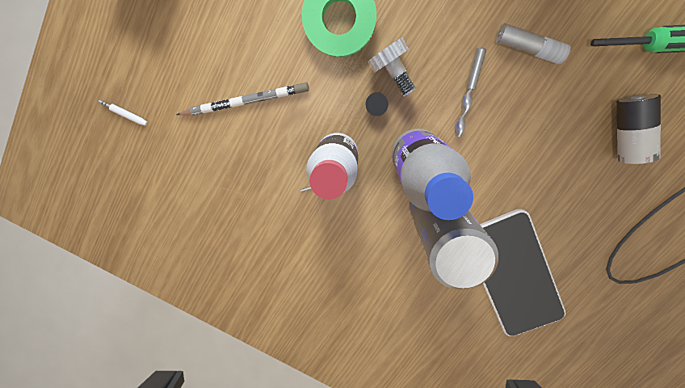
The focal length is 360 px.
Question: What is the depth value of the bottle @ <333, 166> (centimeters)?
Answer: 28.1 cm

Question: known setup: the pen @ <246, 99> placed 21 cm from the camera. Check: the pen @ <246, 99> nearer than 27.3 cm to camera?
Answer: yep

